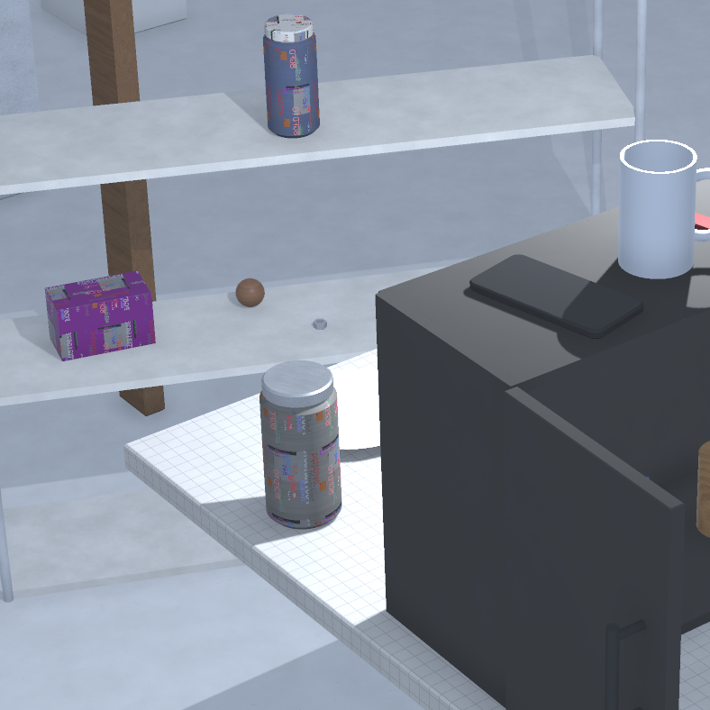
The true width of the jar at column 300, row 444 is 7 cm.
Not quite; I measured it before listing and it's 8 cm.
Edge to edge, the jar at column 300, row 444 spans 8 cm.
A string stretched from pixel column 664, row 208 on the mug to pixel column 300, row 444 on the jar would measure 51 cm.
